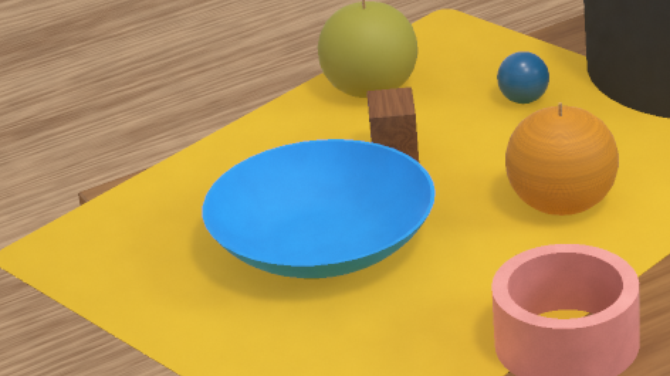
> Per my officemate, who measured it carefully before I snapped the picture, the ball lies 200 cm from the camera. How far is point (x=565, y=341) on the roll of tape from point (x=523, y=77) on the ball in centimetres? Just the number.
48
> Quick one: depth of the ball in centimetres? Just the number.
200
